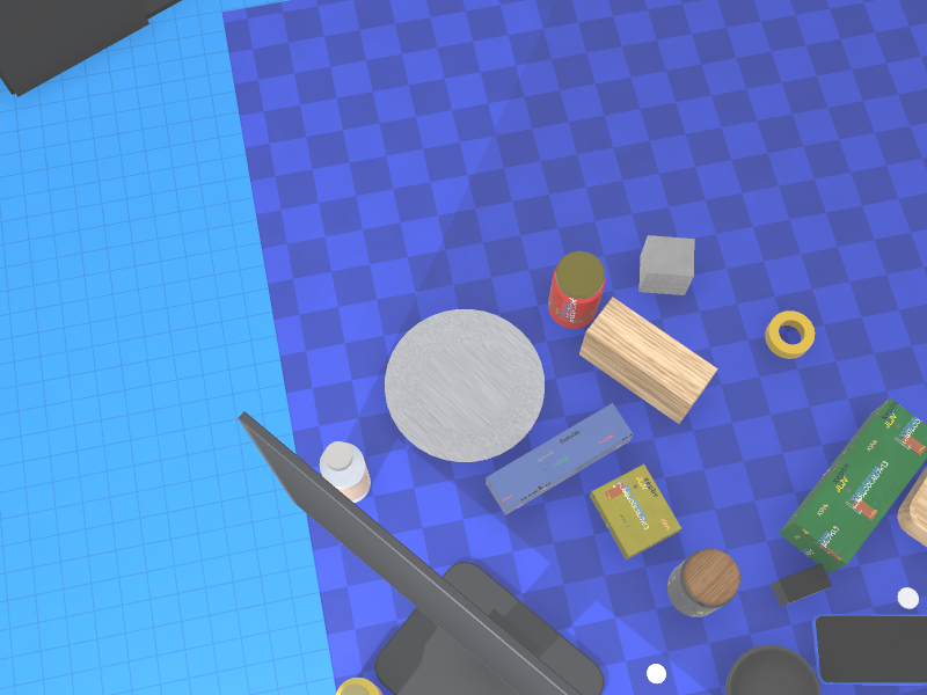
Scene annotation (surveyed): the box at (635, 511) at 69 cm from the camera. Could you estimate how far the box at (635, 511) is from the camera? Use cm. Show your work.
Distance from the camera = 69.0 cm (given)
Answer: 69.0 cm
